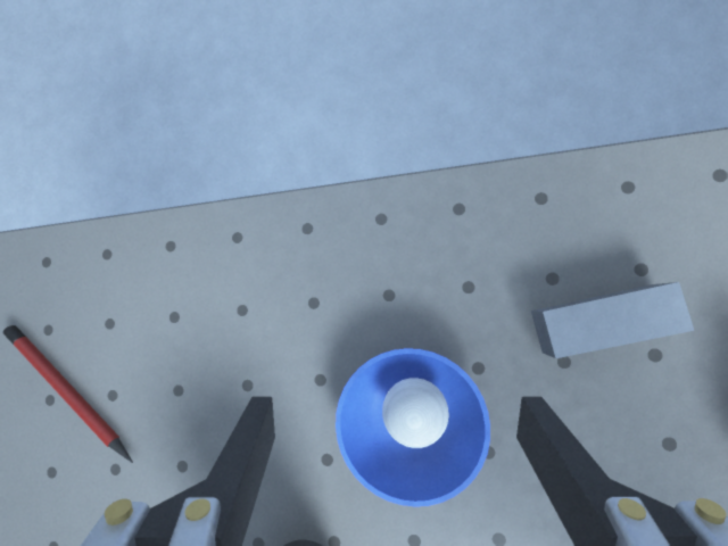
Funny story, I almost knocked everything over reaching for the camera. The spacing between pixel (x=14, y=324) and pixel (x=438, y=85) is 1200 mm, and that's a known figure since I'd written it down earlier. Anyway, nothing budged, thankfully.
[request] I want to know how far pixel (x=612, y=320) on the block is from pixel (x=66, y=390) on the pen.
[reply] About 420 mm
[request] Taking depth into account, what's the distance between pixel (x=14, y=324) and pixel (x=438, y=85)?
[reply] 1200 mm
